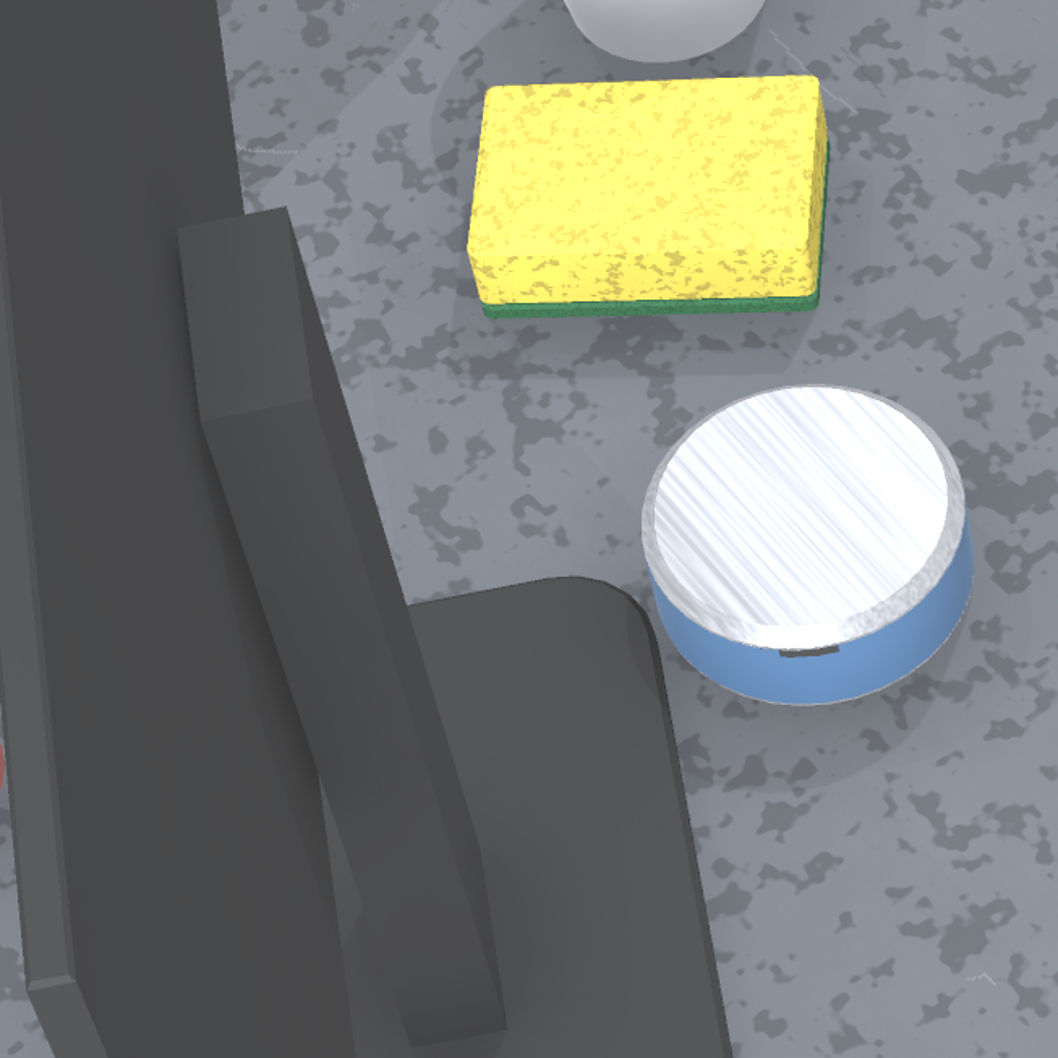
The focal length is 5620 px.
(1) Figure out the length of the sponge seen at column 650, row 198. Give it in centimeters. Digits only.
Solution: 10
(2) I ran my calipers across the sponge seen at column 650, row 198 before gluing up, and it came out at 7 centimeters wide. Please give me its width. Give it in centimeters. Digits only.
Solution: 7
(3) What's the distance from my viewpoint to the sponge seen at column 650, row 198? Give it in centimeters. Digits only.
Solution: 164
